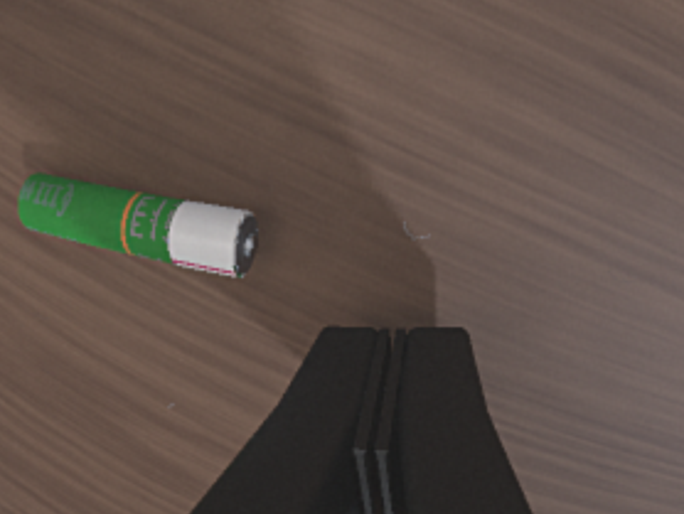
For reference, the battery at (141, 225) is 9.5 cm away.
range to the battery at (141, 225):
9.5 cm.
